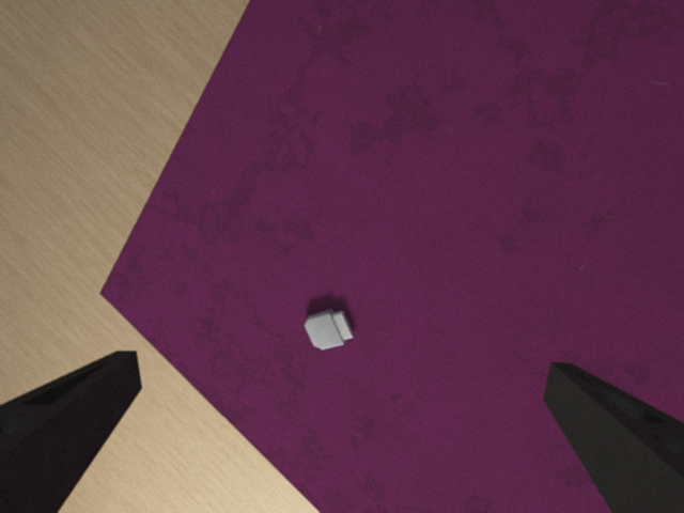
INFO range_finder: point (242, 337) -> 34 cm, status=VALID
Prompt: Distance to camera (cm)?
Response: 34 centimetres

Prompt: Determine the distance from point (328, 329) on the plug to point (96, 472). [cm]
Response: 198.9 centimetres

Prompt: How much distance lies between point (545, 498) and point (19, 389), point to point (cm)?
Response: 218 centimetres

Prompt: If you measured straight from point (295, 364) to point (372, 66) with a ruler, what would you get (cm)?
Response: 23.4 centimetres

